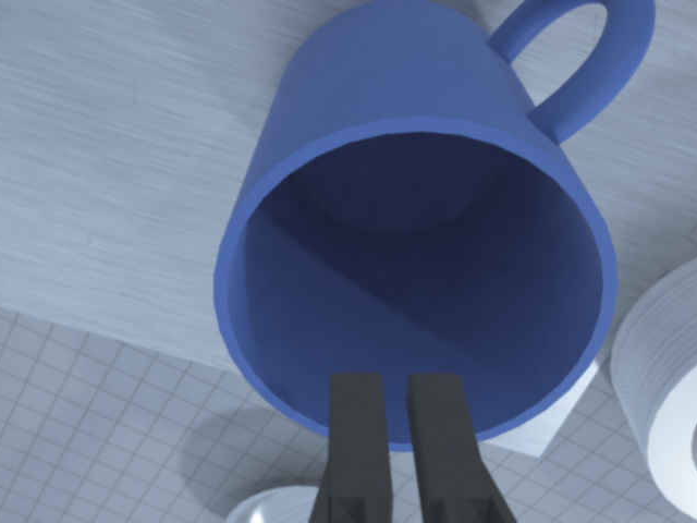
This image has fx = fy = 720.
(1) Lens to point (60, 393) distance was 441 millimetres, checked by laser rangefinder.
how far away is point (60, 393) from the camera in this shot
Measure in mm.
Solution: The depth is 441 millimetres.
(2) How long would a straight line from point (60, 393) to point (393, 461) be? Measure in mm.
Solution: I get 214 millimetres.
